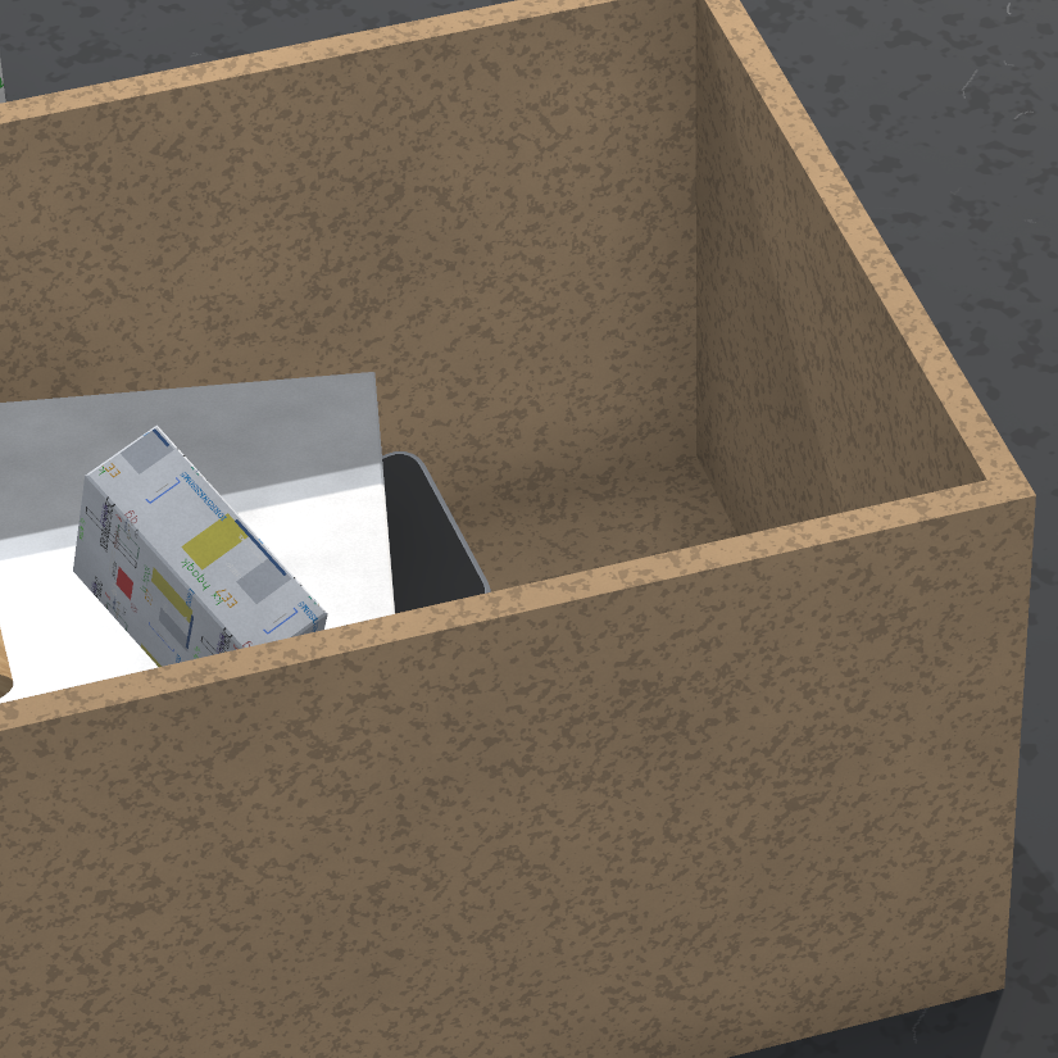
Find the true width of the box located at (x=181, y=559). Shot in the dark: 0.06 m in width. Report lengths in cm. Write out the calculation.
Depth: about 136.2 cm
Endpoints: (91, 472), (248, 646)
Apparent size = sqrt((248 - 91)^2 + (646 - 472)^2) = 234 px
Focal length: about 4550 px
Actual size = depth * apparent size / focal length = 136.2 * 234 / 4550 = 7.0 cm
